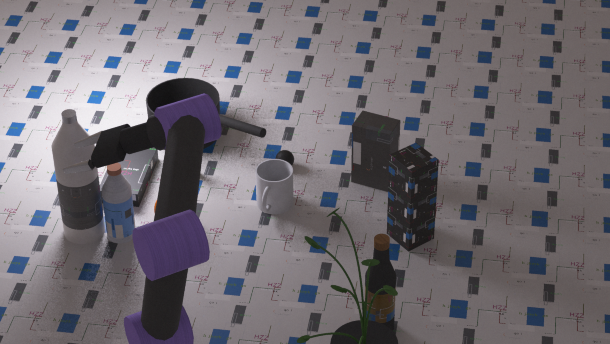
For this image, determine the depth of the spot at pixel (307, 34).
371 cm
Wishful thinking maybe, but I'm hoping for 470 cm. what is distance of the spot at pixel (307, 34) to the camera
371 cm
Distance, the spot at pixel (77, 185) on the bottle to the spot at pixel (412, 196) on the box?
69 cm
